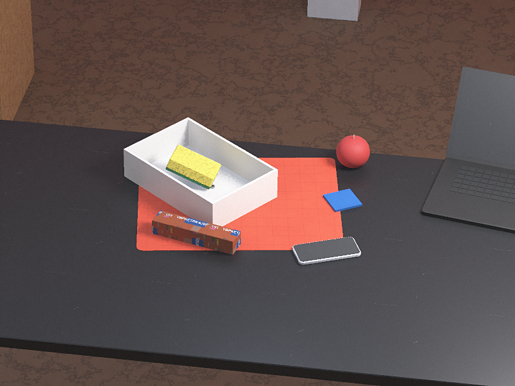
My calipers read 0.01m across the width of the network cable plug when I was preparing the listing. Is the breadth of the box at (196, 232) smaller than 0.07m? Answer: Yes.
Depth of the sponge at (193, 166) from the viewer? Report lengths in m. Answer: 4.6m.
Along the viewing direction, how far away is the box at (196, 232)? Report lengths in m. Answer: 4.43m.
